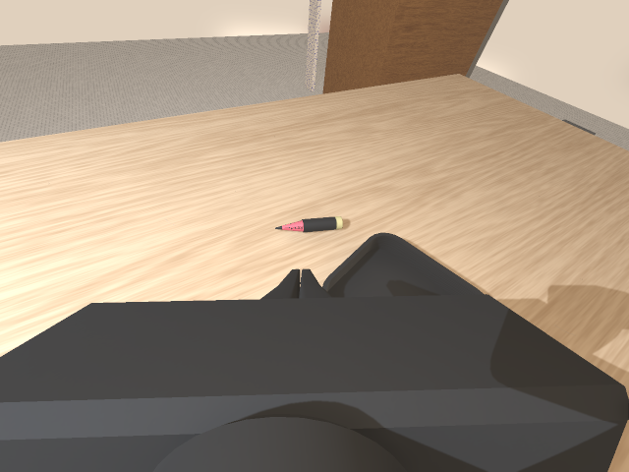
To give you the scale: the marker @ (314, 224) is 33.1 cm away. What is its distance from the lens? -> 33.1 cm.
